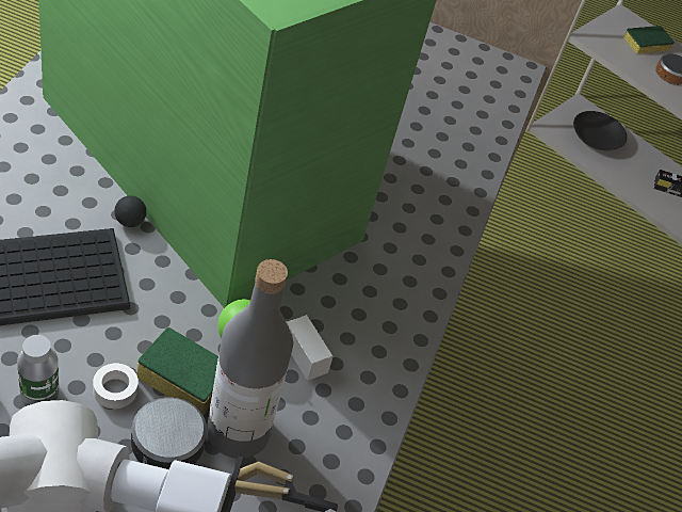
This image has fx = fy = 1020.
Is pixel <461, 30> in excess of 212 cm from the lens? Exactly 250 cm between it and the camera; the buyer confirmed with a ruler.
yes

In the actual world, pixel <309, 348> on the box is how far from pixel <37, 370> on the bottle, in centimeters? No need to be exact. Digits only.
45

